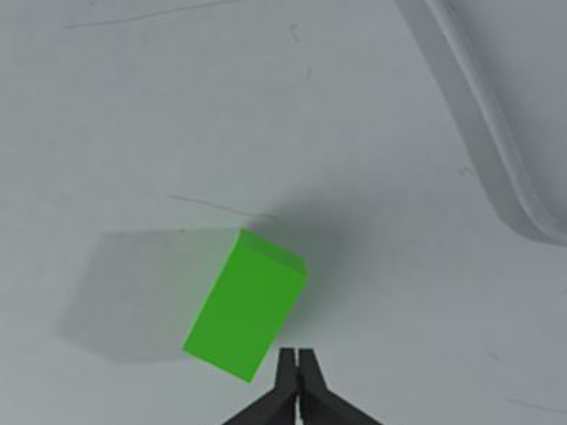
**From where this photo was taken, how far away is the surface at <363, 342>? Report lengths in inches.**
8.5 in

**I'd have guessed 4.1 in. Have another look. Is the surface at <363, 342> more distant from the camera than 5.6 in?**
Yes

